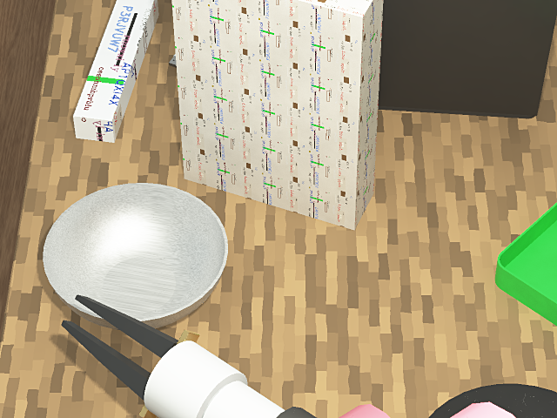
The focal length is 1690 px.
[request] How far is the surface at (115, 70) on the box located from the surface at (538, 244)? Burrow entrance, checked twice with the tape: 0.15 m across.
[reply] 0.51 m
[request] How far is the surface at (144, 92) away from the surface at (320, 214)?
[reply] 0.28 m
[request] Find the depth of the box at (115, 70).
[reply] 1.88 m
